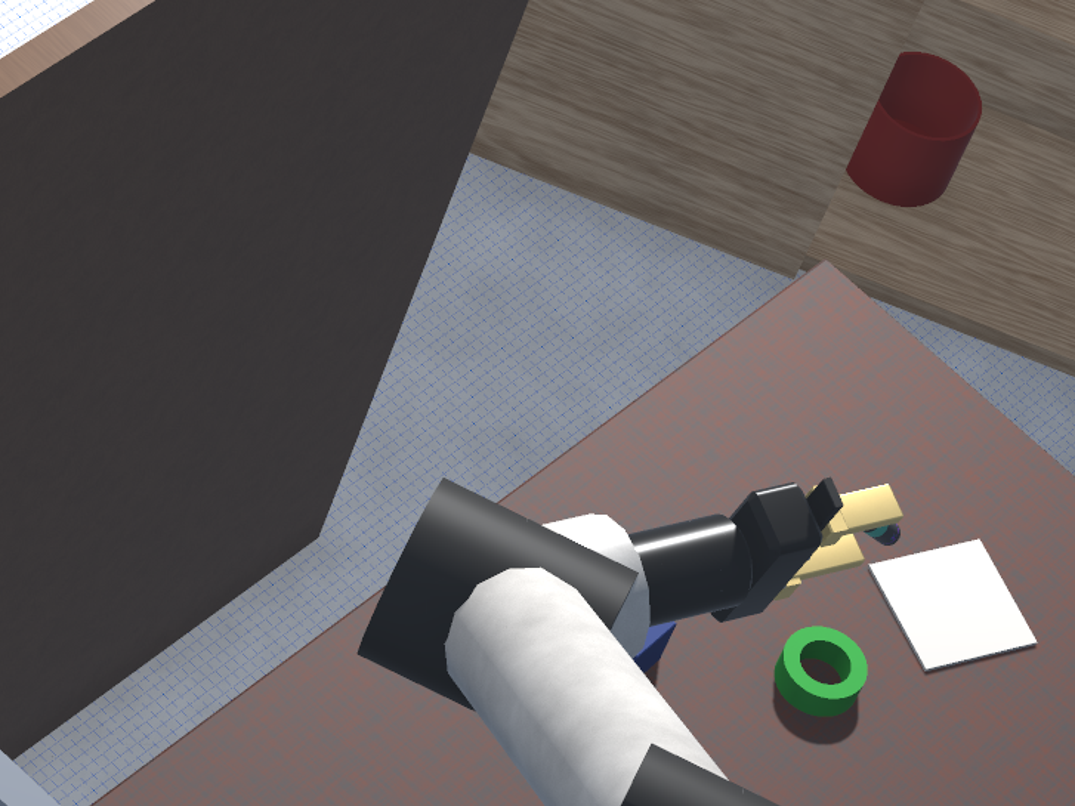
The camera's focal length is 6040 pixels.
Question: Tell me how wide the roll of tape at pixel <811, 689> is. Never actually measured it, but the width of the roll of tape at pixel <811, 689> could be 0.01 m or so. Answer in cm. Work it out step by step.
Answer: Distance from the camera ≈ 357.2 cm
Opposite edges: (781, 652), (859, 691)
Span in the image = √((859 − 781)² + (691 − 652)²) = 87 px
True span = distance from the camera × span in the image ÷ focal length = 357.2 × 87 ÷ 6040 = 5.1 cm
